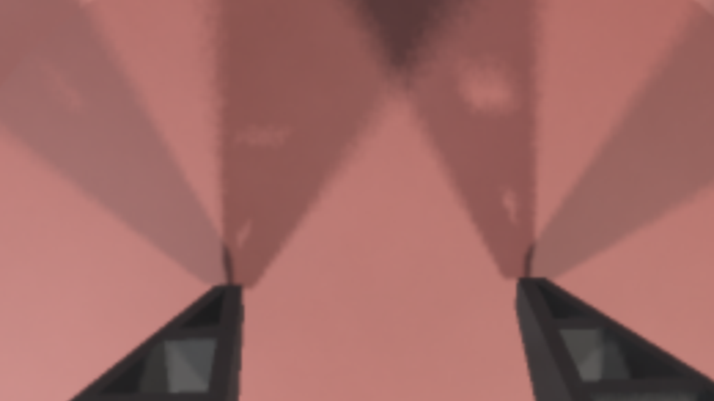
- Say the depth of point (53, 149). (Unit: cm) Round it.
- approximately 15 cm
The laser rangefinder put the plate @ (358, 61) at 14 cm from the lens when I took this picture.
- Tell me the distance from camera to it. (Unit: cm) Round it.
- 14 cm
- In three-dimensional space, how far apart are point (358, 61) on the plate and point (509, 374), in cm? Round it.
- approximately 6 cm
